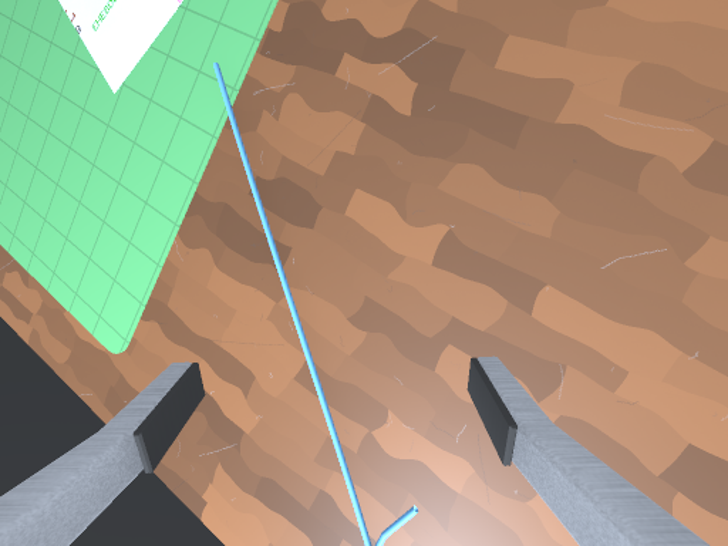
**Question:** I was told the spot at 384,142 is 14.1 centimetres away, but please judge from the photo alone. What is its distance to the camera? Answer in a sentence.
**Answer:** Seen from the camera, the spot at 384,142 lies at a depth of 16.6 centimetres.

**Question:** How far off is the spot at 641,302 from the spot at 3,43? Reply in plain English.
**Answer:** Straight-line distance, the spot at 3,43 to the spot at 641,302: 49.8 centimetres.

